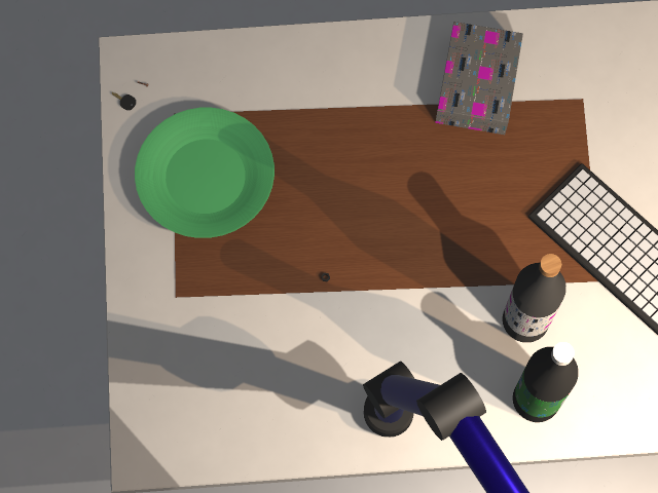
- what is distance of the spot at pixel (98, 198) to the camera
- 10.7 feet
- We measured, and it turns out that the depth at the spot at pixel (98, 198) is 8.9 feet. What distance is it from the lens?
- 8.9 feet
